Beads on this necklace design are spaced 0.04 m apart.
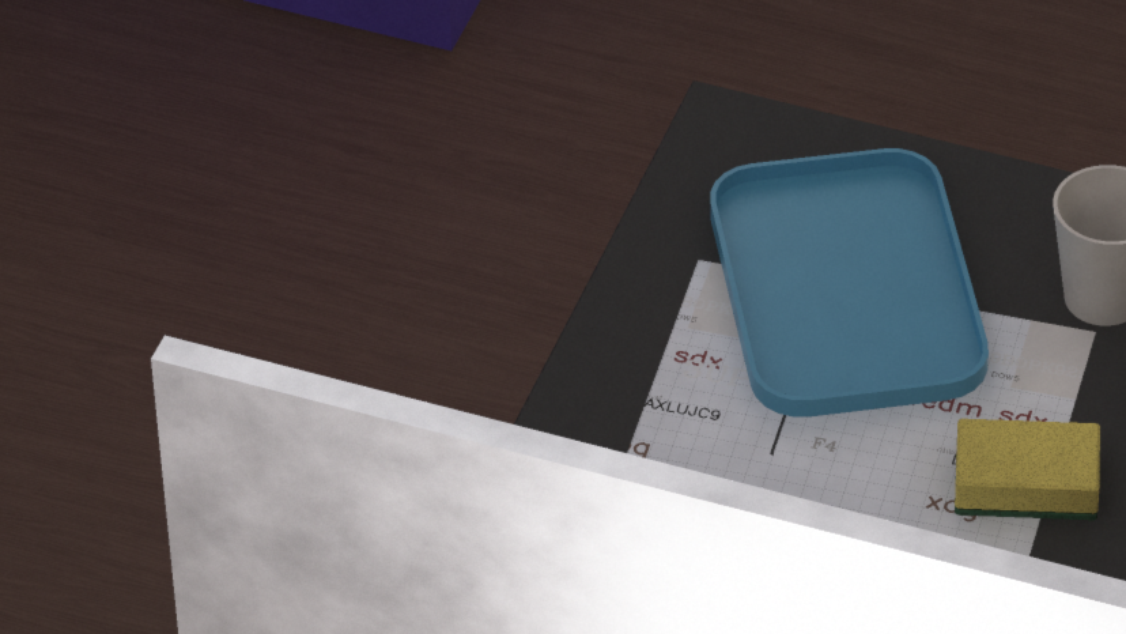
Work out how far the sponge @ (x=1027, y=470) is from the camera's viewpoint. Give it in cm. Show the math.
Physical size ≈ 9.8 cm
Endpoints: (957, 466), (1100, 472)
Size in pixels = √((1100 − 957)² + (472 − 466)²) = 143 px
Focal length ≈ 5830 px
Distance from the camera = focal length × physical size ÷ size in pixels = 5830 × 9.8 ÷ 143 = 399.5 cm
